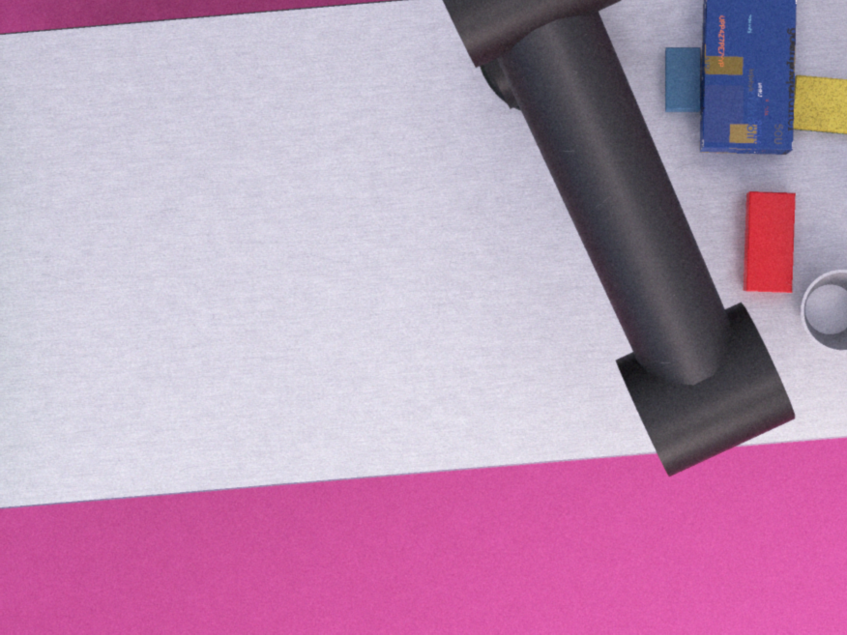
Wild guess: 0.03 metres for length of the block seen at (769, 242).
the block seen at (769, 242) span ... 0.1 metres
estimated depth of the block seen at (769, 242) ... 1.78 metres
